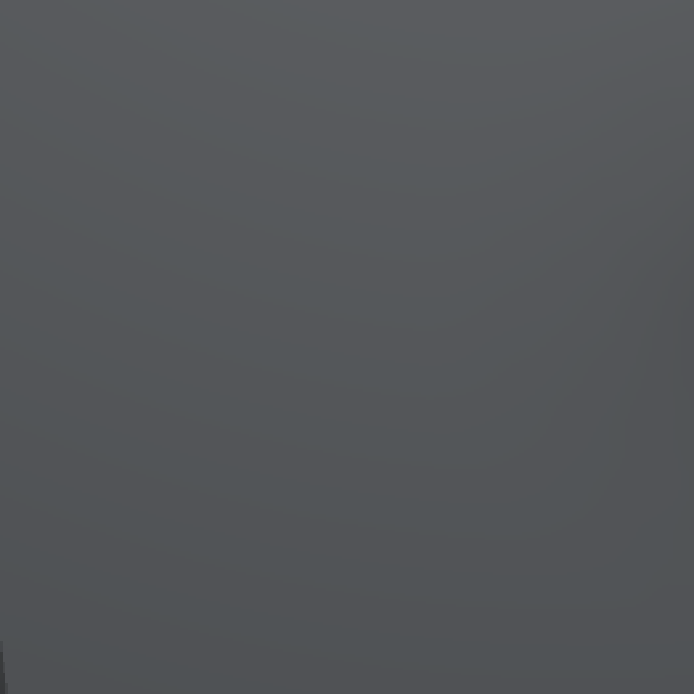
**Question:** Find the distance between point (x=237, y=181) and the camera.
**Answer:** Depth: 15.9 cm.

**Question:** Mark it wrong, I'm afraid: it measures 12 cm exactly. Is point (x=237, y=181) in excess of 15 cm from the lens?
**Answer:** no

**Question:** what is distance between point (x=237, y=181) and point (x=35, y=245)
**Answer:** 2.5 cm

